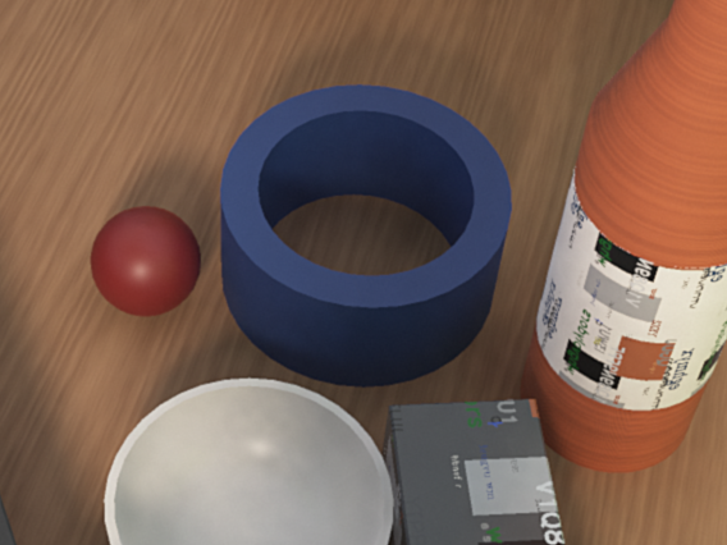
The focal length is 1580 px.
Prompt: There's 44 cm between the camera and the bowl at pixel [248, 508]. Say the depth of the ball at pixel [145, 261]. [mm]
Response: About 456 millimeters

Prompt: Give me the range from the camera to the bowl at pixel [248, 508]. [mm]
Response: 440 millimeters

